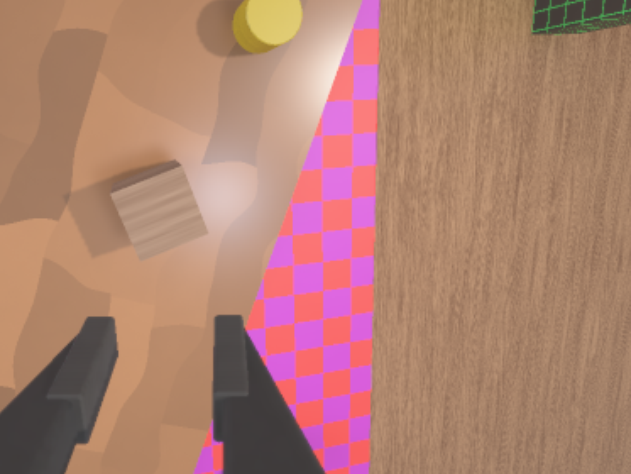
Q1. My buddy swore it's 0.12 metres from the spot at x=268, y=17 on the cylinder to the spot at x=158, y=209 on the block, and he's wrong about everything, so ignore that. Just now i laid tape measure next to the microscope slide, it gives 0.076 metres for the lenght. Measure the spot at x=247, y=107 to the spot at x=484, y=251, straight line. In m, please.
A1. 1.423

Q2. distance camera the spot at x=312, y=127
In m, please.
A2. 0.348

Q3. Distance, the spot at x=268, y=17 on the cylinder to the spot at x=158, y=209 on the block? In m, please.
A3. 0.138

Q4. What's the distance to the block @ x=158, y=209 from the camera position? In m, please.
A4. 0.271

